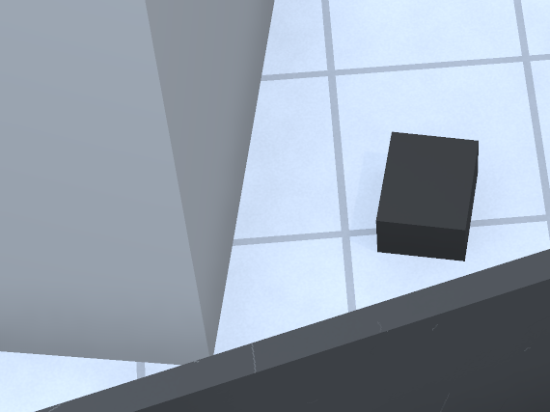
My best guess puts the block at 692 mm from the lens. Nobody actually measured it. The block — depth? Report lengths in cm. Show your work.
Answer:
True size ~ 2.5 cm
Opposite edges: (381, 191), (473, 201)
Apparent size = sqrt((473 - 381)**2 + (201 - 191)**2) = 93 px
Focal length ~ 2090 px
Distance from the camera = focal length * true size / apparent size = 2090 * 2.5 / 93 = 56.2 cm
